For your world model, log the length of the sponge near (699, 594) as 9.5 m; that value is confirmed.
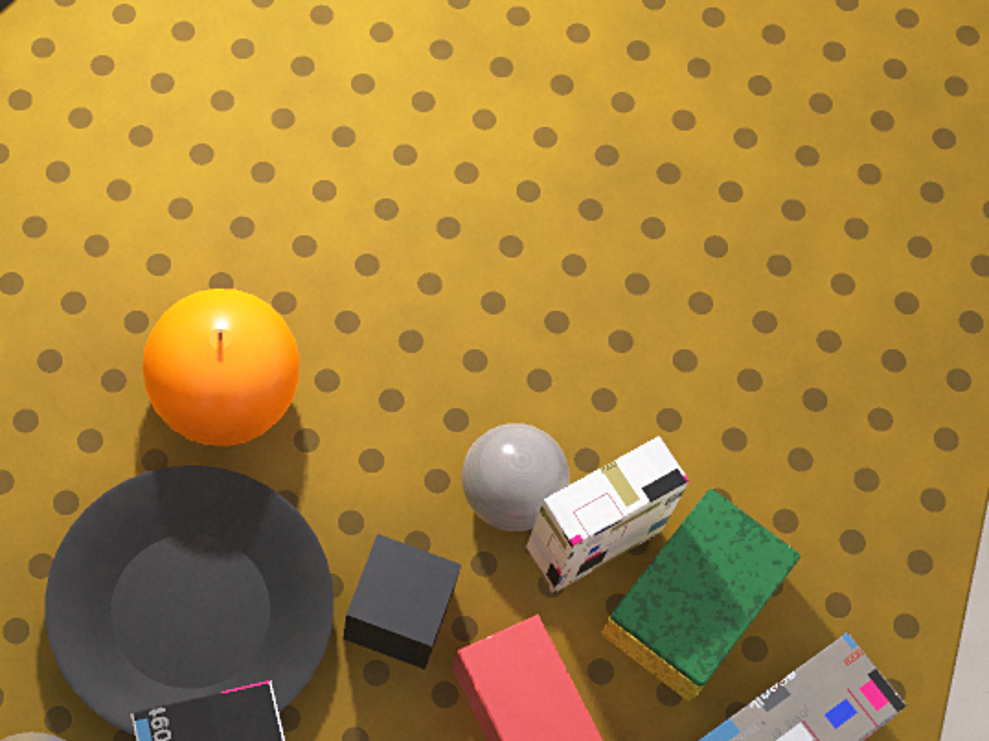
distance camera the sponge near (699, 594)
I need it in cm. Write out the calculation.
9.5 m can't be right, so I'll go by the picture.
Physical size ≈ 9.5 cm
Opposite edges: (645, 666), (755, 521)
Apparent size = sqrt((755 - 645)^2 + (666 - 521)^2) = 182 px
Focal length ≈ 2160 px
Depth = focal length * physical size / apparent size = 2160 * 9.5 / 182 = 112.7 cm
